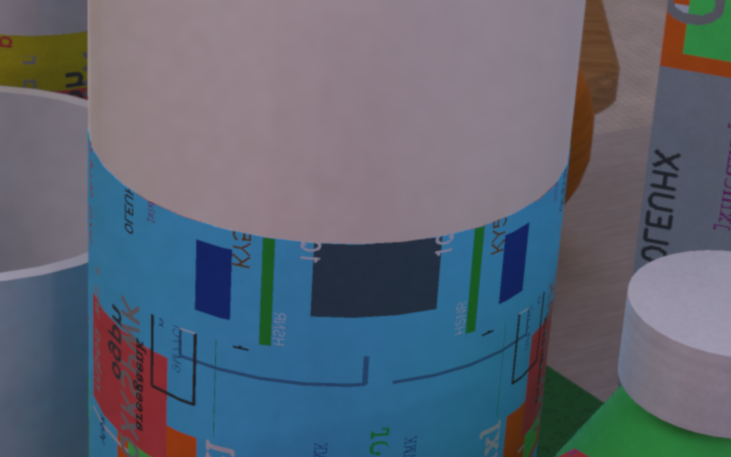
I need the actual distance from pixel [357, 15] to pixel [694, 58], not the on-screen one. 0.125 m
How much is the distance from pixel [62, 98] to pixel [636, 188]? 0.257 m
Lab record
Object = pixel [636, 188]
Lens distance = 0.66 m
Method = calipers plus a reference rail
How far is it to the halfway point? 0.33 m
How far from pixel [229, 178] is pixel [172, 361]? 0.035 m
